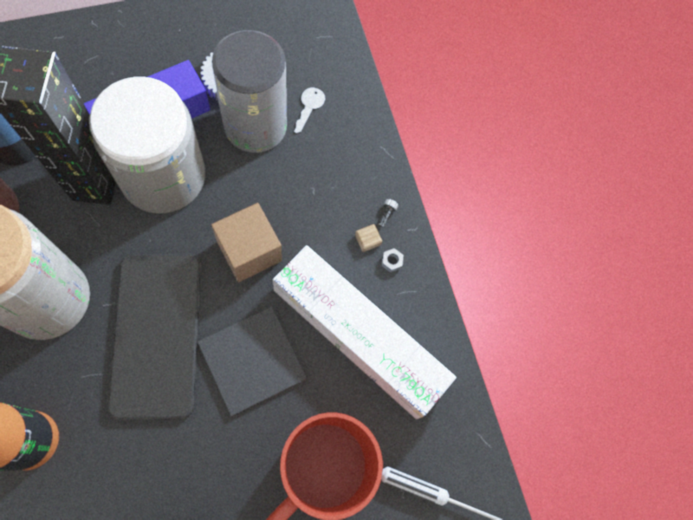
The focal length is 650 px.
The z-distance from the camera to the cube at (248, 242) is 23.7in.
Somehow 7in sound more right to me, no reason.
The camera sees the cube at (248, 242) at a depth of 23.7in.
